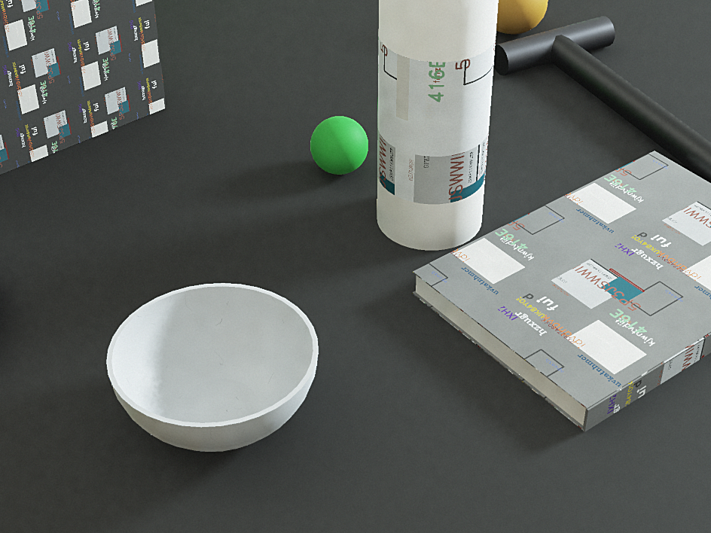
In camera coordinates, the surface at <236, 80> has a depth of 105.5 centimetres.
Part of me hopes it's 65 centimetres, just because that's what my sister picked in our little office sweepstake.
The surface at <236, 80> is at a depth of 105.5 centimetres.
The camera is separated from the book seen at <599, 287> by 81 centimetres.
